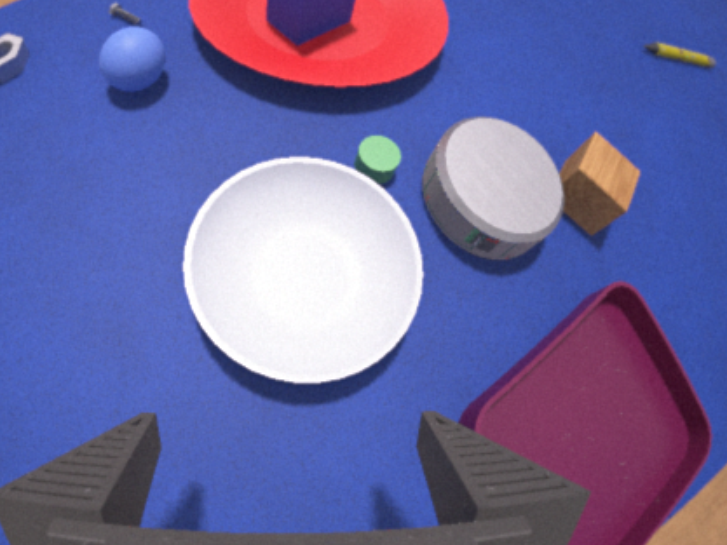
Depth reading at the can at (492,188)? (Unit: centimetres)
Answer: 26.6 cm
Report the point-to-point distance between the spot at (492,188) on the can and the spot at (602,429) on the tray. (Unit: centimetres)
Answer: 16.1 cm
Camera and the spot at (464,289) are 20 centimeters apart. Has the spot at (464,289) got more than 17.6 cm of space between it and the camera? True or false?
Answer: true
